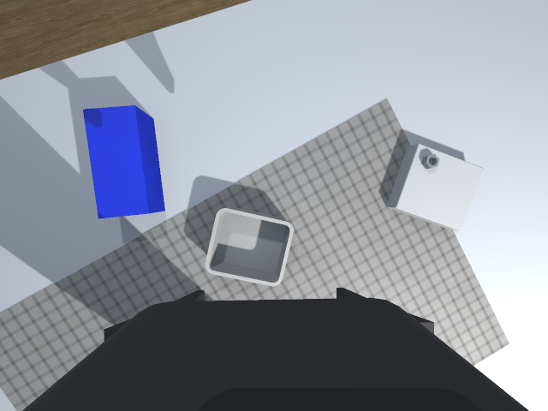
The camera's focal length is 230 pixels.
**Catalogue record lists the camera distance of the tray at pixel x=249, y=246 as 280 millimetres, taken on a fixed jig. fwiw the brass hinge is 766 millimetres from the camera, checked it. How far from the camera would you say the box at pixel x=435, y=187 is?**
about 272 millimetres

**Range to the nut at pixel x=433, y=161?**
about 267 millimetres

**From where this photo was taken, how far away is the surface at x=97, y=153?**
about 229 millimetres

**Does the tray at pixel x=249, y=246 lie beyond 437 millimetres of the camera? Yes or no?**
no

